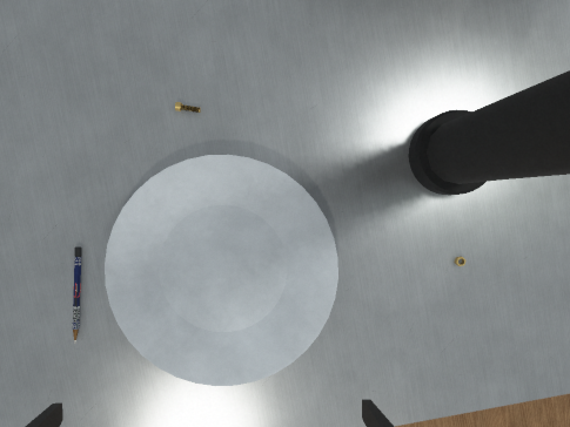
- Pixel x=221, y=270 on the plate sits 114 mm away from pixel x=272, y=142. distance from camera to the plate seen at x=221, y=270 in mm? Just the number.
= 321
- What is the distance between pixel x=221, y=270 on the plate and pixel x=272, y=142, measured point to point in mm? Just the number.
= 114
